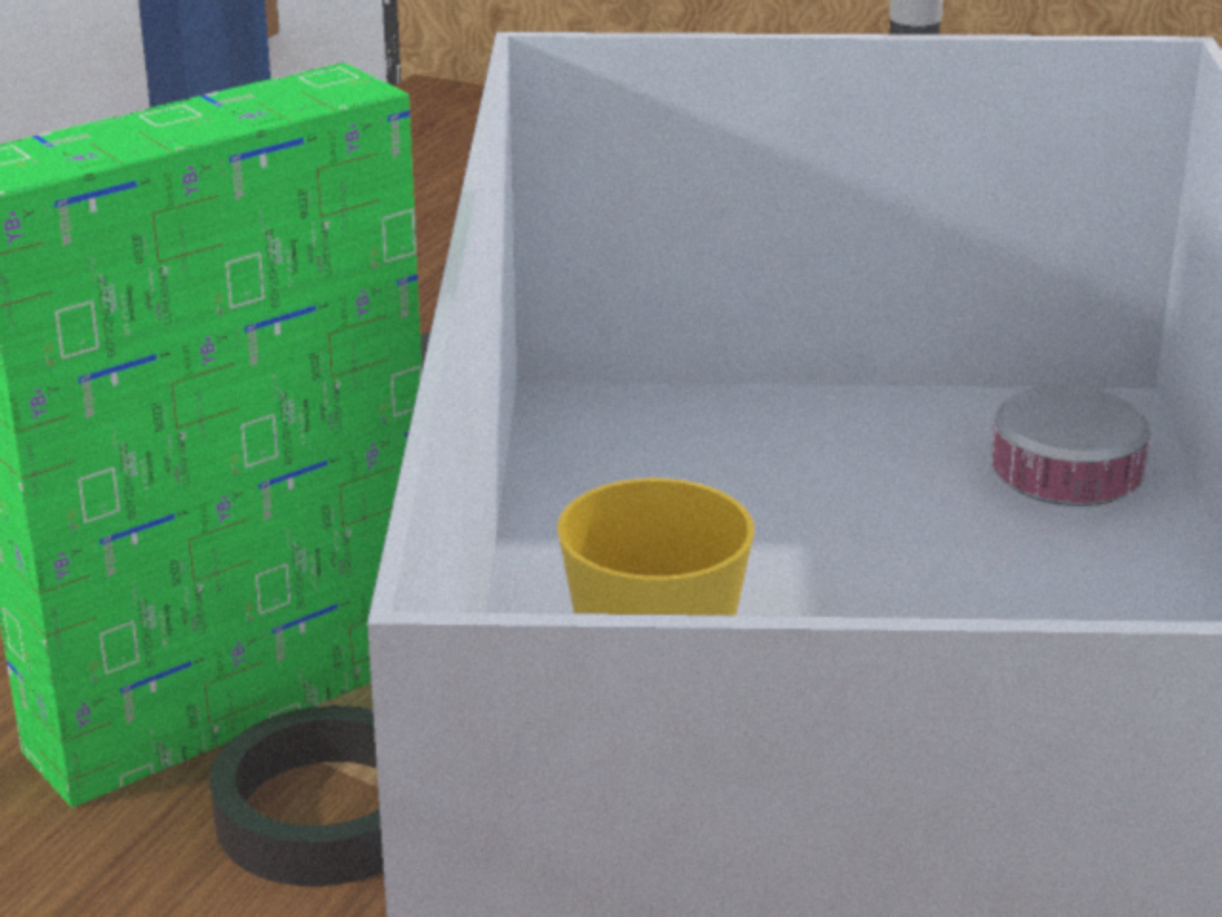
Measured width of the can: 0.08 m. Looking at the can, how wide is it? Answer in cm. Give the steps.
Real size = 8.0 cm (from the question)
Answer: 8.0 cm
